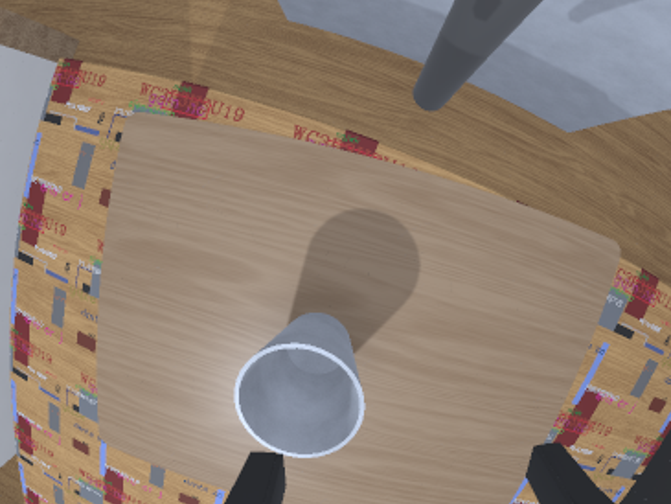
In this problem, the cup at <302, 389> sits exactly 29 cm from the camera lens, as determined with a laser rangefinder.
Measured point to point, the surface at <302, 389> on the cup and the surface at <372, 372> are 5.9 cm apart.
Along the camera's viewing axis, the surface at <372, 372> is 31.3 cm out.
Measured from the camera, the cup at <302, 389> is 29 cm away.
